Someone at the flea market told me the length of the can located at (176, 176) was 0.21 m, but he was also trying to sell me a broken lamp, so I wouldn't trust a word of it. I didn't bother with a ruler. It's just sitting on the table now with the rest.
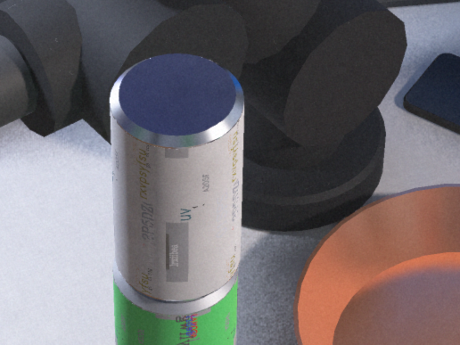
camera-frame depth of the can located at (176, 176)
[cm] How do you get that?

True span ≈ 13.2 cm
Edges: (176, 53), (176, 300)
Span in the image = 300 − 53 = 247 px
Focal length ≈ 2220 px
Distance from the camera = focal length × true span / span in the image = 2220 × 13.2 / 247 = 118.6 cm
